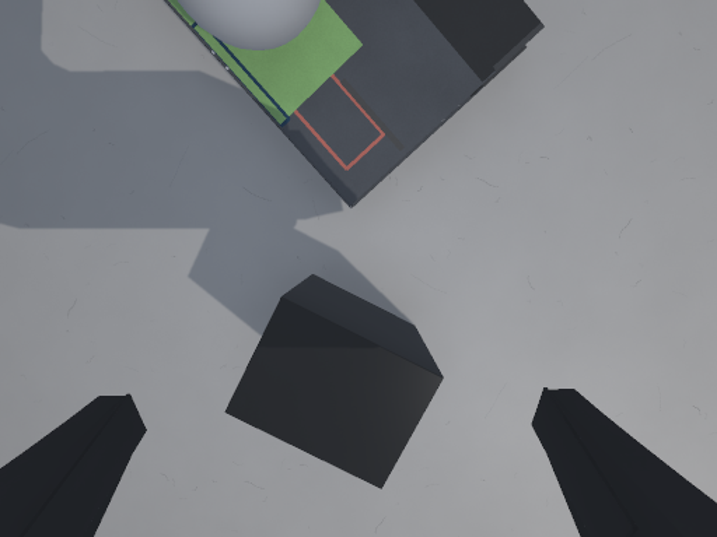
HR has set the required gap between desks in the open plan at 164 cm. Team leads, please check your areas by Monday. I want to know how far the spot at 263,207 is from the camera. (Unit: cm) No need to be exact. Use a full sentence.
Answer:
The range from the camera to the spot at 263,207 is 18 cm.
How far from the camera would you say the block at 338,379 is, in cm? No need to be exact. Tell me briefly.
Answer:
The block at 338,379 is at a depth of 12 cm.
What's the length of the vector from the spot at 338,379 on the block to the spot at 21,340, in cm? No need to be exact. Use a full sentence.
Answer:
The straight-line distance between the spot at 338,379 on the block and the spot at 21,340 is 19 cm.
